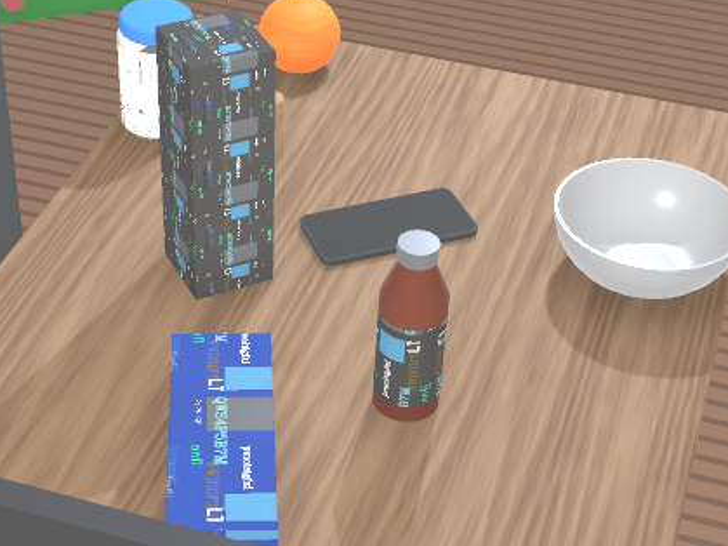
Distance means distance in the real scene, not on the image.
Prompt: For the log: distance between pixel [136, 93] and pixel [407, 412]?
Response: I get 44.2 centimeters.

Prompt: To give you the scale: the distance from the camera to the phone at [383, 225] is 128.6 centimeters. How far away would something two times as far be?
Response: Going by the figure you gave, it's 257.2 centimeters.

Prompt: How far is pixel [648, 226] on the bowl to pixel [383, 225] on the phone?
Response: Straight line: 21.3 centimeters.

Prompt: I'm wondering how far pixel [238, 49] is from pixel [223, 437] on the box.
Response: 28.2 centimeters

